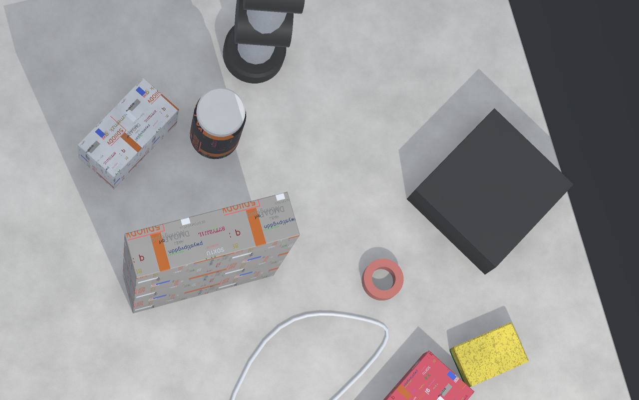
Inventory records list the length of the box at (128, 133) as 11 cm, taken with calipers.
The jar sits 154 cm from the camera.
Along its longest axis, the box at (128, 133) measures 11 cm.
